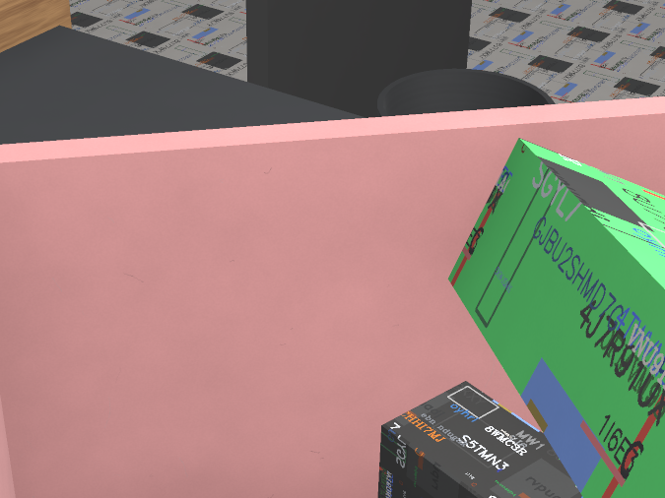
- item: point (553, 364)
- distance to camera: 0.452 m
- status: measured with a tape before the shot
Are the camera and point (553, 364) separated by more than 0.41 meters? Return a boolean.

True

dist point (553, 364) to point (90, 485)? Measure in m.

0.239 meters

